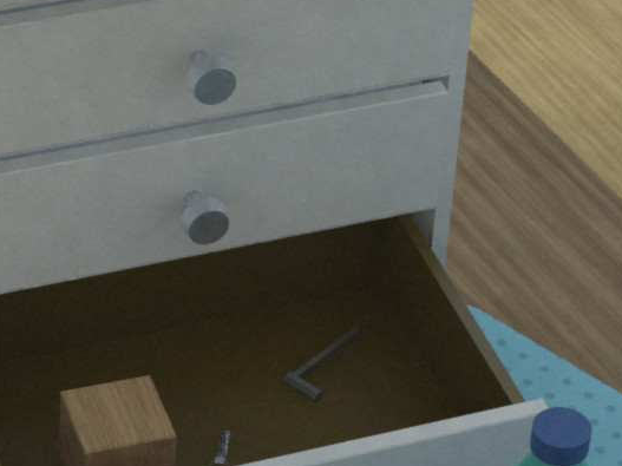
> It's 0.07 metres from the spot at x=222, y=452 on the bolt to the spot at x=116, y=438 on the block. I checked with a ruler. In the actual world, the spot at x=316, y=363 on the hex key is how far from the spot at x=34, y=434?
0.15 metres
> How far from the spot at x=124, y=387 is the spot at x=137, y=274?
0.09 metres
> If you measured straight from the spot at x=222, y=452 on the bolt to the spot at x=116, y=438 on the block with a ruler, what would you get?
0.07 metres
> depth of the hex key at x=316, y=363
1.55 metres
